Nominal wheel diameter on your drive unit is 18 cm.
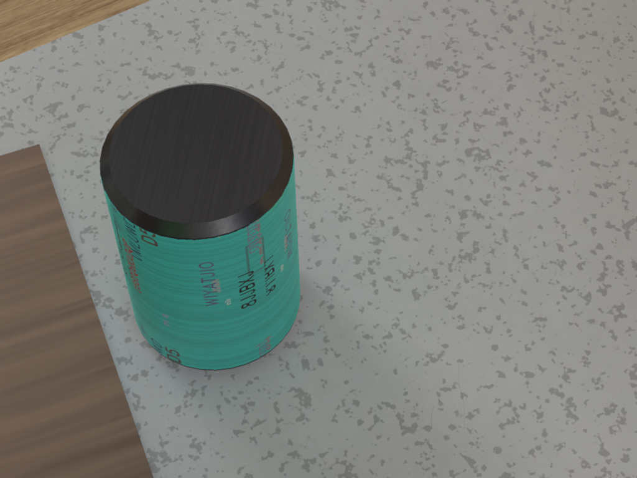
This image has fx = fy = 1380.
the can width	7.2 cm
